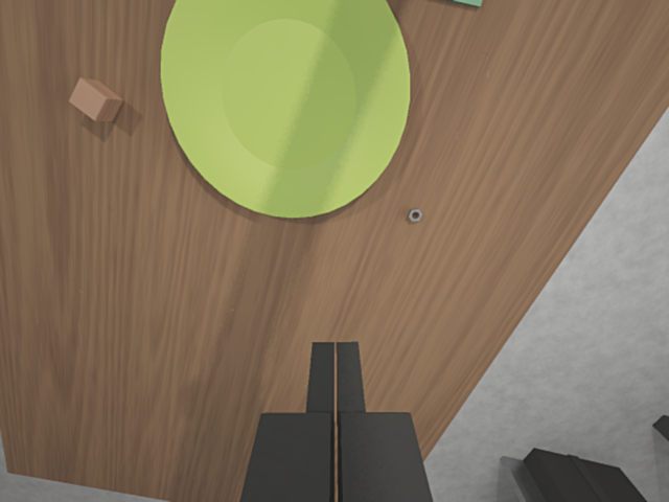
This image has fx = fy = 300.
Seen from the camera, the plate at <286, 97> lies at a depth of 28.7 centimetres.
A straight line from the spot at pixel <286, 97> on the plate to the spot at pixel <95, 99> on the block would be 16.9 centimetres long.
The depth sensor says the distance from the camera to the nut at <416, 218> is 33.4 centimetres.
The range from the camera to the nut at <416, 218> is 33.4 centimetres.
